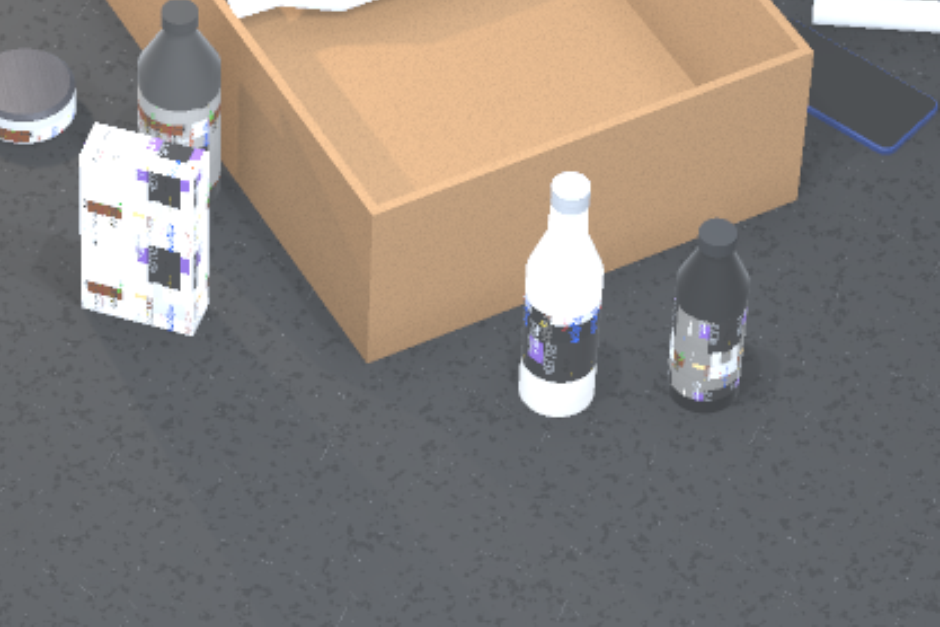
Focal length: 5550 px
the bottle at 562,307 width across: 6 centimeters
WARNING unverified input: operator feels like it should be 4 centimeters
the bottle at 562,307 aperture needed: 6 centimeters
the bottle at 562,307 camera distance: 429 centimeters
